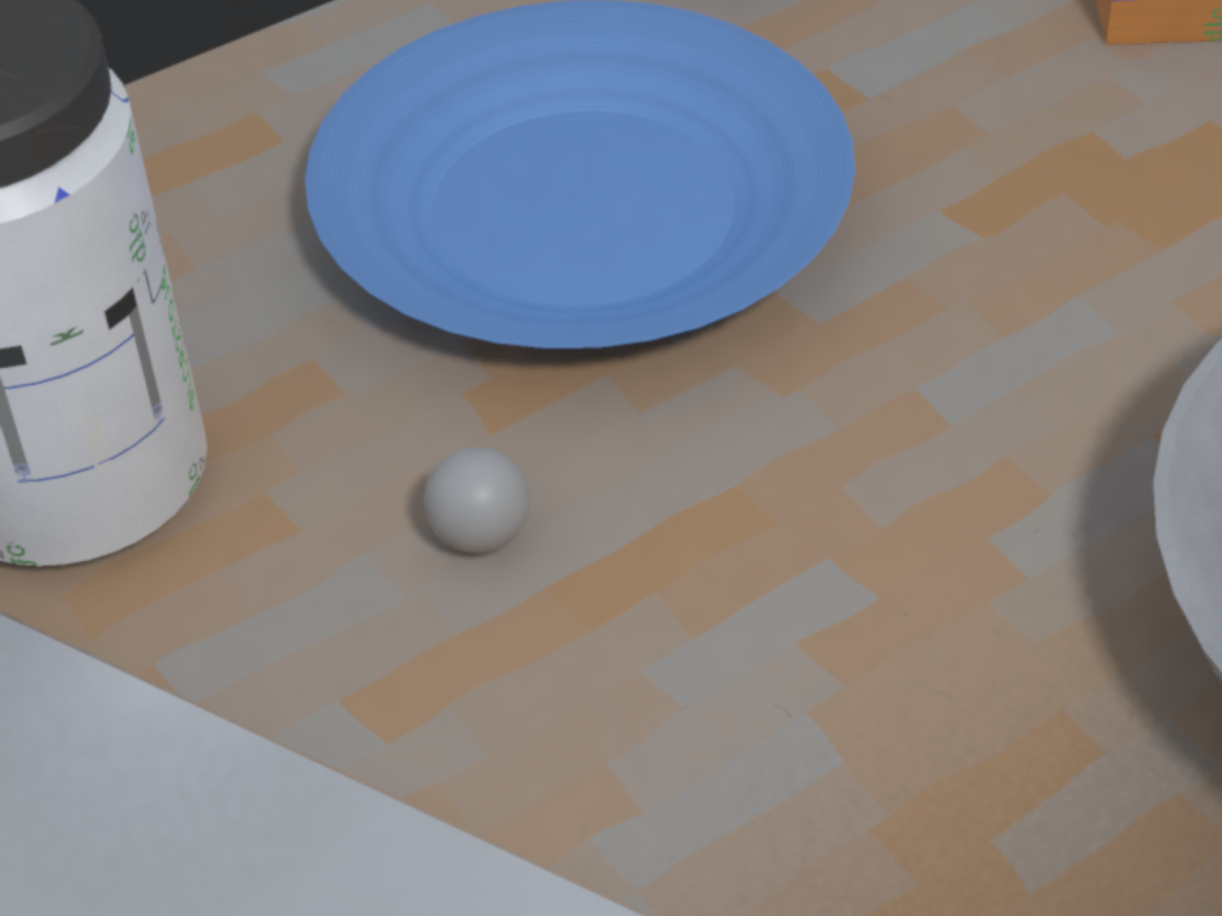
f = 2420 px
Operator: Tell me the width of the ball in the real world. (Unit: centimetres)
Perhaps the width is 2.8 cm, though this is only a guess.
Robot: 2.4 cm
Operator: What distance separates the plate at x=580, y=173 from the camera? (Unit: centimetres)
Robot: 67.3 cm
